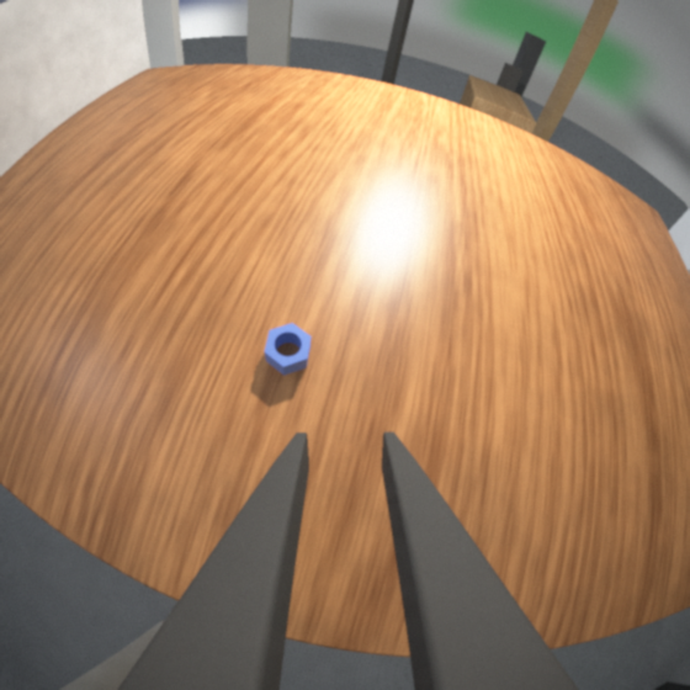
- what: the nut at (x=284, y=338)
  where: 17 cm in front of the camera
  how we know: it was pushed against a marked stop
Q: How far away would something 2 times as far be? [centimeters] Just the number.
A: 34
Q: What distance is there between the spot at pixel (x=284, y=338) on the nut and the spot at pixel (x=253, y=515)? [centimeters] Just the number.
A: 12.6
